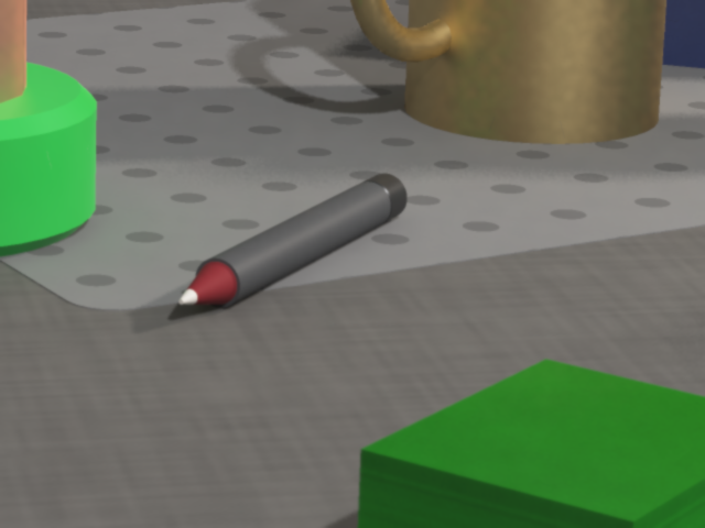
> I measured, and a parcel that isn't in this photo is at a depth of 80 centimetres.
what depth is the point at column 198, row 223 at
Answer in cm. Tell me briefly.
The camera is 75.6 cm from the point at column 198, row 223.
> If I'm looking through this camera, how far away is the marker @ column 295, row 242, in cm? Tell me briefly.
70.9 cm.
